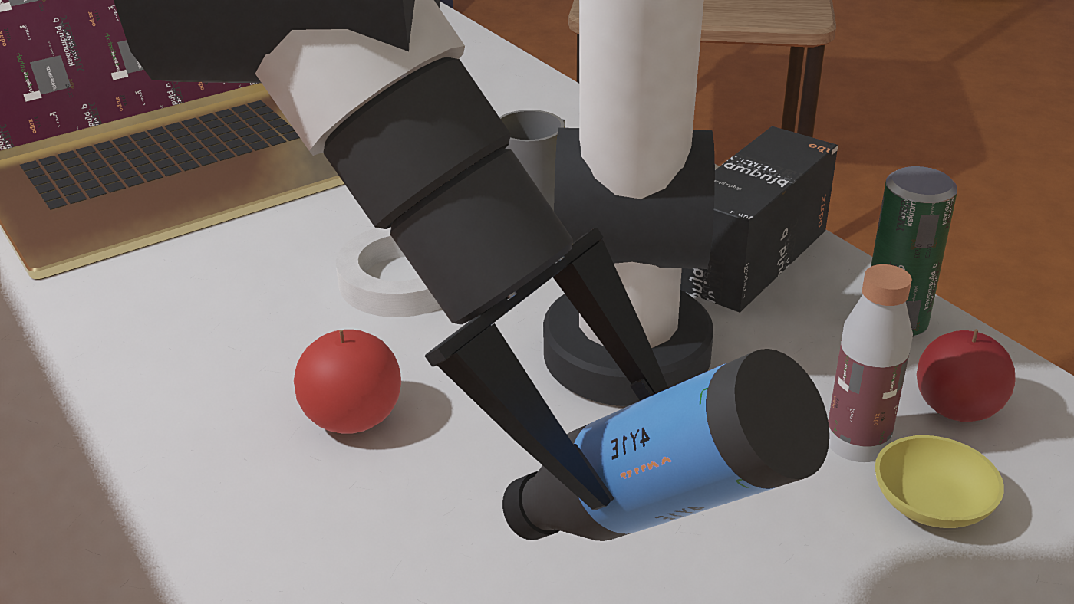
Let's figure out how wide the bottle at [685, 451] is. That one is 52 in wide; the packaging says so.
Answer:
That 52 in doesn't fit this picture. I'd estimate 2 in.
